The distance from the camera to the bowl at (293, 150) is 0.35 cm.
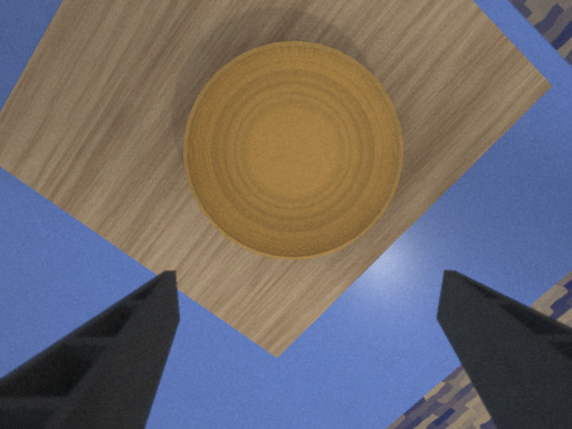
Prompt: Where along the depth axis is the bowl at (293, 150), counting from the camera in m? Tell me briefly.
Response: That 0.35 cm doesn't fit this picture. I'd estimate 0.35 meters.

